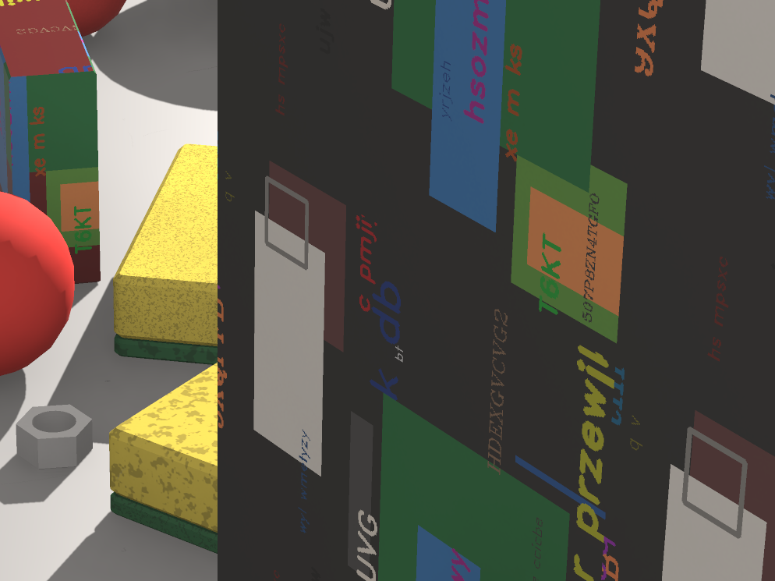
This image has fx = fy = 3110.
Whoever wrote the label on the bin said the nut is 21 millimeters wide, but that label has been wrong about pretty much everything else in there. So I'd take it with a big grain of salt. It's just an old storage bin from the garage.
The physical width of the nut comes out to 22 millimeters.
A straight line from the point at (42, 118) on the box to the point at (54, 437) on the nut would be 126 millimeters long.
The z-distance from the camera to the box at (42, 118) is 976 millimeters.
